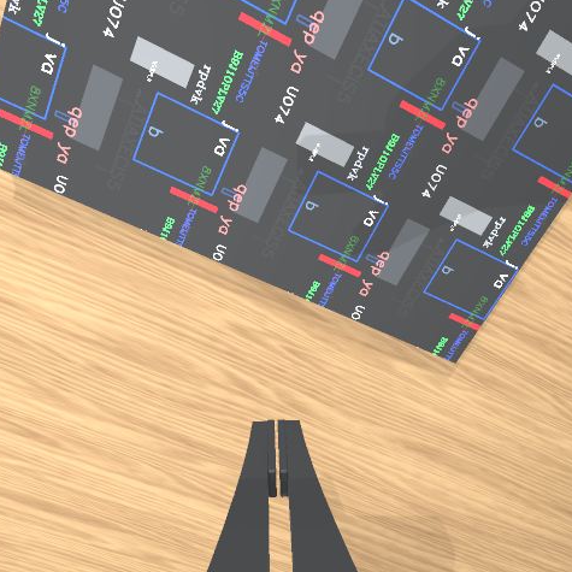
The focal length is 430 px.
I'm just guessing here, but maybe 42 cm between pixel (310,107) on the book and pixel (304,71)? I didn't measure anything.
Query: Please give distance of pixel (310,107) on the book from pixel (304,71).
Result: 1.4 cm.
